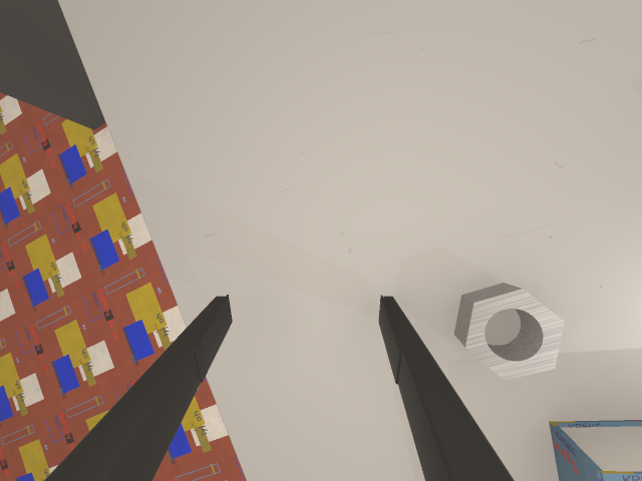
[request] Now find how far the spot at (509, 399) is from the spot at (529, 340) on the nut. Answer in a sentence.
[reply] As the crow flies, the spot at (529, 340) on the nut to the spot at (509, 399) is 1.2 inches.
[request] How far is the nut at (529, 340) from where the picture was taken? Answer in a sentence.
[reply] The nut at (529, 340) is at a depth of 4.5 inches.
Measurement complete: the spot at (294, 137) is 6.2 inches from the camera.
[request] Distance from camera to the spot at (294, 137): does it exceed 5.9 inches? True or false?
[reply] True.
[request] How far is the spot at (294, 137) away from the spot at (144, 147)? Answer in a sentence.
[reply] The segment joining the spot at (294, 137) and the spot at (144, 147) has a length of 3.9 inches.
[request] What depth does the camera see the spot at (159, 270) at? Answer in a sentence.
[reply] The z-distance from the camera to the spot at (159, 270) is 44.1 inches.
